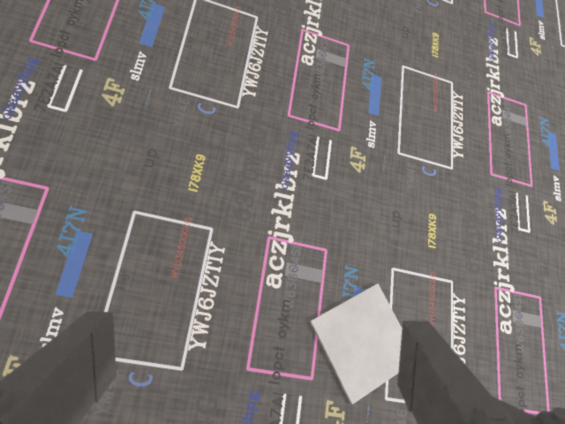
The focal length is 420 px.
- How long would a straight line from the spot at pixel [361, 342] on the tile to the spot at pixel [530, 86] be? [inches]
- approximately 15.1 inches
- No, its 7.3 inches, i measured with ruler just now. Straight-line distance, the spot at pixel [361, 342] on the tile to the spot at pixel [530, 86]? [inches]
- 7.3 inches
